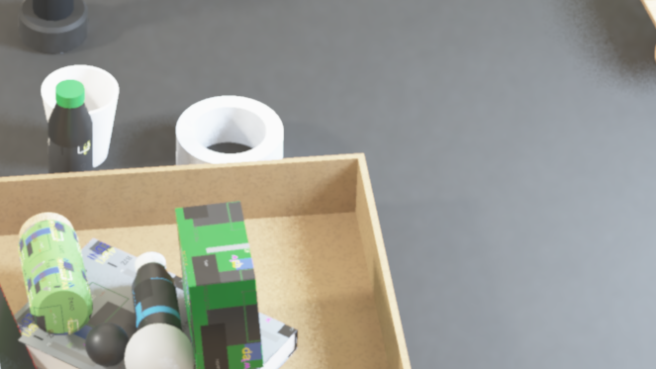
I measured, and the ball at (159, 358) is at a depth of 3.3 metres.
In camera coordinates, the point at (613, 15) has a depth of 3.74 metres.
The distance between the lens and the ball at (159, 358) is 3.3 metres.
